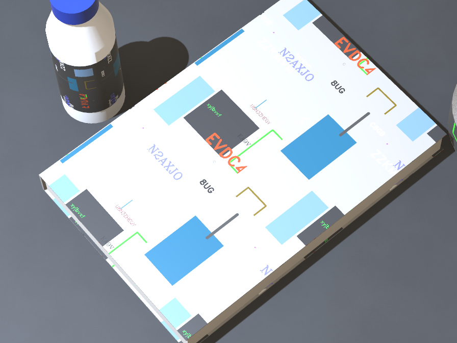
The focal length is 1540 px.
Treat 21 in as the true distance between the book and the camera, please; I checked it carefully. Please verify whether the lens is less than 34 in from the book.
yes
